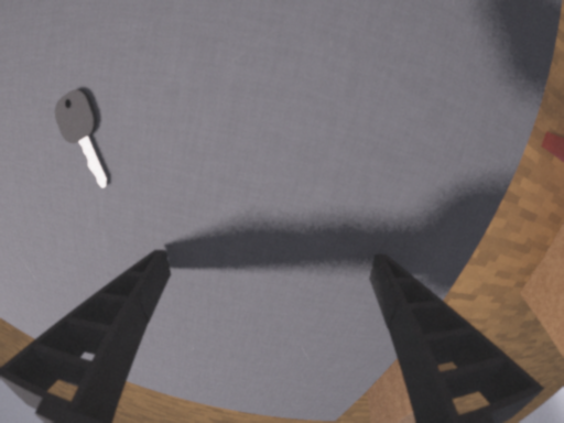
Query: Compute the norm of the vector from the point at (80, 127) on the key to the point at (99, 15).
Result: ~4.5 cm
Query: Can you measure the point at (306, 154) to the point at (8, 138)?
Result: ~15.1 cm
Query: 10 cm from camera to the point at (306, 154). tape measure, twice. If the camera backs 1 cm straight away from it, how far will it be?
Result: 11 cm
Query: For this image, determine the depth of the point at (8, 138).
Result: ~9.7 cm
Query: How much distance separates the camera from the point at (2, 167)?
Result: ~10.4 cm
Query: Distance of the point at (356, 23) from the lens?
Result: ~7.8 cm
